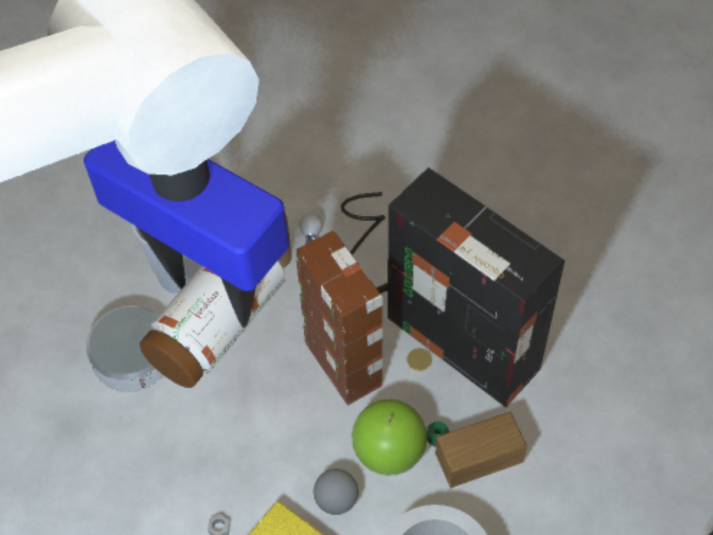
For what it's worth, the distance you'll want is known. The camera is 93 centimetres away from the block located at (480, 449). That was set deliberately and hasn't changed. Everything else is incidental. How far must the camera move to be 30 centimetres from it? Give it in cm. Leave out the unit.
63
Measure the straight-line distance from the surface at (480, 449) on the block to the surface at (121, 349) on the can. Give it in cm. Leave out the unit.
28.8
